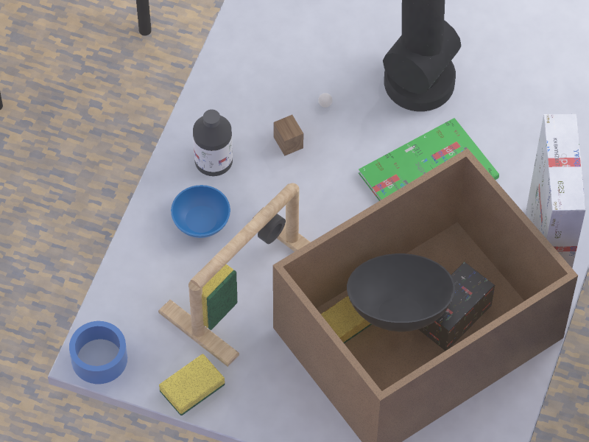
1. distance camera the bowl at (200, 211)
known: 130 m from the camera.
It looks closer to 3.92 m, so I'd double-check that 130 m.
